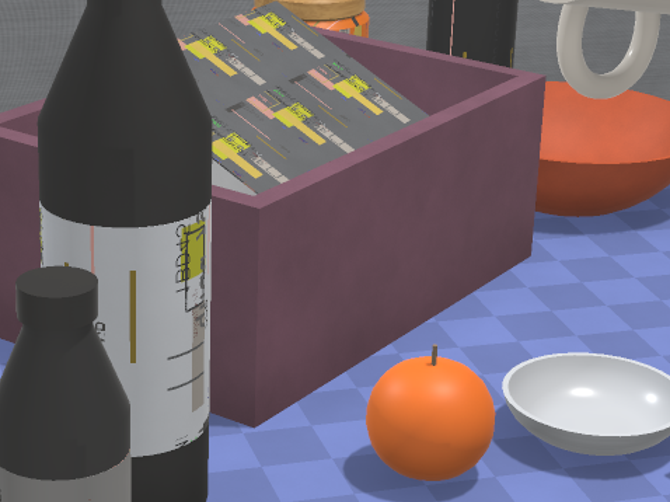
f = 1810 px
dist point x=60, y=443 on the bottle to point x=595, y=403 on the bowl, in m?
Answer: 0.38
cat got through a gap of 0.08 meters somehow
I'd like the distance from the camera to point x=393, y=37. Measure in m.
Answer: 1.713
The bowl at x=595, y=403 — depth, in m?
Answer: 0.958
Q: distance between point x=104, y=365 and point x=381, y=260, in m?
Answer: 0.345
